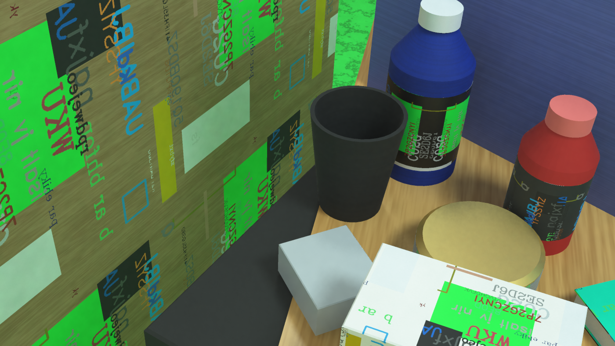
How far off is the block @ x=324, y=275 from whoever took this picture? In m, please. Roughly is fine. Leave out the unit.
0.49

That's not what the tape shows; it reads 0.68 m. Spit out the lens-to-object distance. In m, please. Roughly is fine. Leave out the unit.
0.68

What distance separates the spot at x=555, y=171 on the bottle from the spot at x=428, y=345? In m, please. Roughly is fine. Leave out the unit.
0.24

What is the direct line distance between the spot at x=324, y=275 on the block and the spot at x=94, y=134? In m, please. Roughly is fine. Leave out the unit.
0.66

